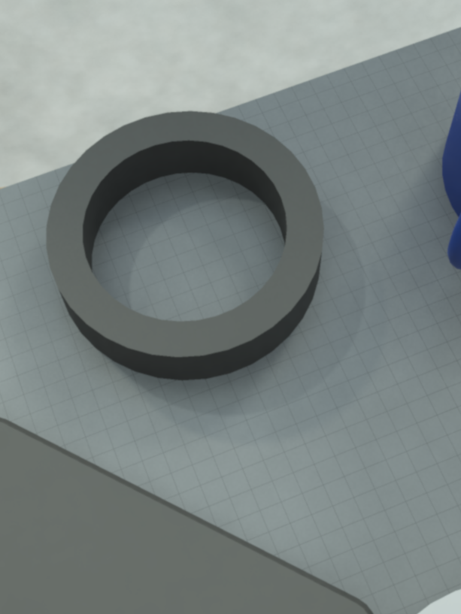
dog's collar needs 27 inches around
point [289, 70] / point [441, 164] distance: 19.6 inches
